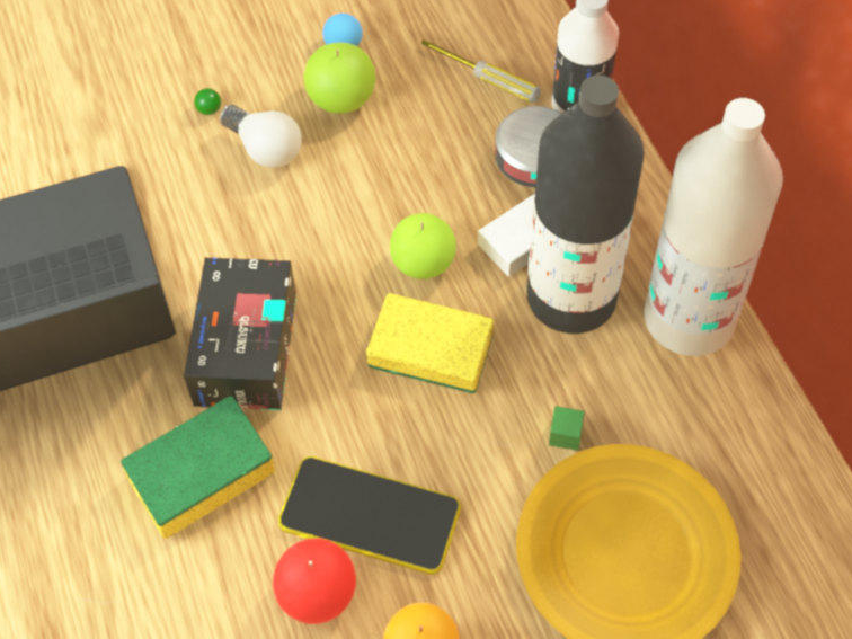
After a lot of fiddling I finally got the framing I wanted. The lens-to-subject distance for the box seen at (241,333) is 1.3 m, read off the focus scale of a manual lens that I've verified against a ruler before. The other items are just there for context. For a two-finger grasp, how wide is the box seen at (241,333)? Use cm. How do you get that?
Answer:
Depth ≈ 130.0 cm (given)
Edge pixels: (193, 327), (290, 339)
Size in the image = √((290 - 193)² + (339 - 327)²) = 98 px
Focal length ≈ 1420 px
Physical size = depth × size in the image / focal length = 130.0 × 98 / 1420 = 9.0 cm
